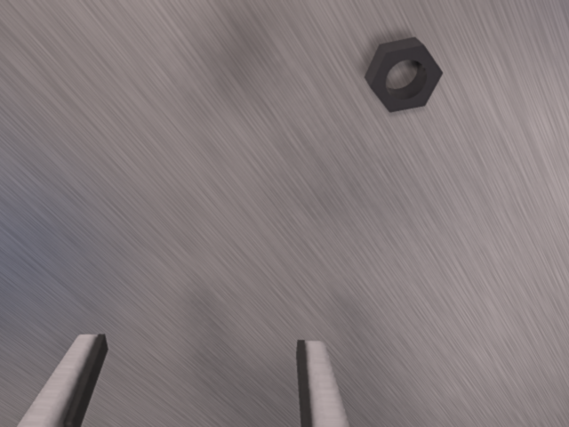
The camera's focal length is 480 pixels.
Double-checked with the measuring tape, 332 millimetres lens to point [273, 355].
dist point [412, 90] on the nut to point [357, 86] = 25 millimetres.
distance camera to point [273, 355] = 332 millimetres.
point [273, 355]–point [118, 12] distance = 235 millimetres.
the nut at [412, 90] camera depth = 223 millimetres.
